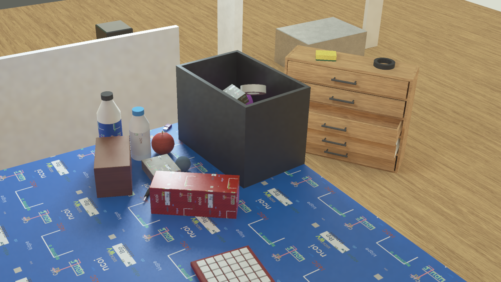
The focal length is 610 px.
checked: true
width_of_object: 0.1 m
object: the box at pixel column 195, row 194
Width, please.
0.1 m
